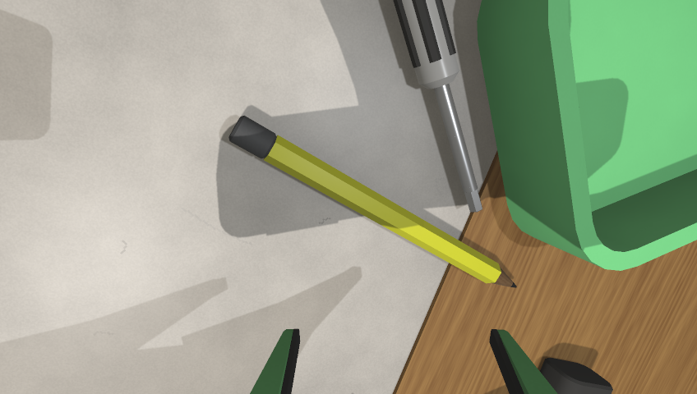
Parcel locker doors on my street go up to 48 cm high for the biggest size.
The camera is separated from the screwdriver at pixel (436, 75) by 16 cm.
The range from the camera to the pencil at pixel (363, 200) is 17 cm.
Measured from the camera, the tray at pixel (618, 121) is 20 cm away.
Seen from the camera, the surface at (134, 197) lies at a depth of 16 cm.
